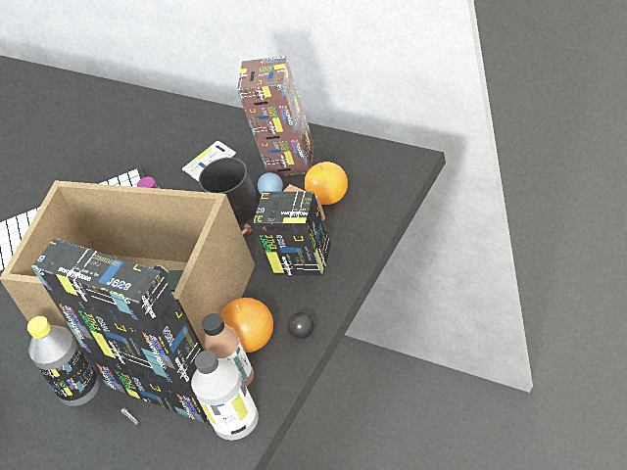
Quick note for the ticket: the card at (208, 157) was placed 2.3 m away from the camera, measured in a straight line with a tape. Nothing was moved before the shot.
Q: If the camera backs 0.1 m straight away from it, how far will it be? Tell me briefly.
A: Going by the figure you gave, it's 2.4 m.
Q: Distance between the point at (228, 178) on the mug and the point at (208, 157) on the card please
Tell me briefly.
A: Straight line: 0.12 m.
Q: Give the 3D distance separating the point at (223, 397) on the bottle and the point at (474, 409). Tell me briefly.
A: I get 1.35 m.
